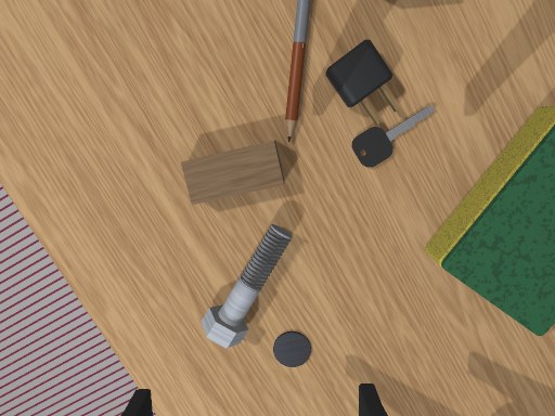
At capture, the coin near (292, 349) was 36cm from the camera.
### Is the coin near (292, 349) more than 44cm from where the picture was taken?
No.

